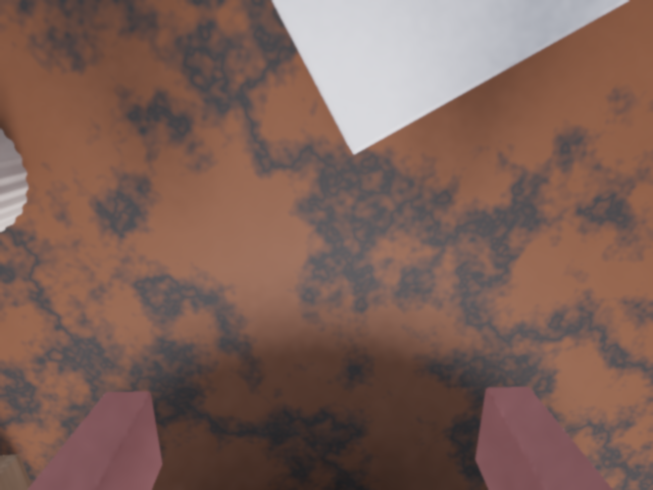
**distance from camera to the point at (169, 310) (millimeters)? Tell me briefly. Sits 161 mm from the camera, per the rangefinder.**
The stated value is 161 millimetres.

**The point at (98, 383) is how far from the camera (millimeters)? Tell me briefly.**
The depth is 171 millimetres.

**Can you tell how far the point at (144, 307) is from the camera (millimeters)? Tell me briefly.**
It's 160 millimetres away.

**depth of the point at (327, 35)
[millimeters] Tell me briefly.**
Depth: 103 millimetres.

